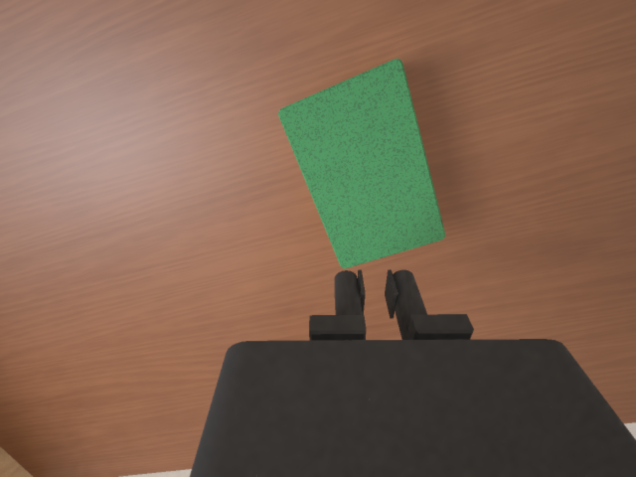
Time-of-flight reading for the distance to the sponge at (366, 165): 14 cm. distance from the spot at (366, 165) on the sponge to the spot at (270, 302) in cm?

About 12 cm.

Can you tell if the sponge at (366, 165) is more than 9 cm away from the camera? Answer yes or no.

Yes.

